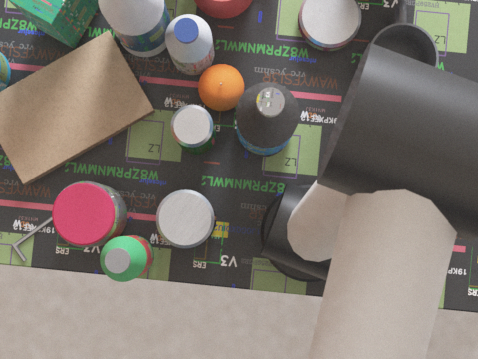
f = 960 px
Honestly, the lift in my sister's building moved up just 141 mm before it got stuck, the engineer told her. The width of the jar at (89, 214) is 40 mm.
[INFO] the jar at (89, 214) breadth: 40 mm
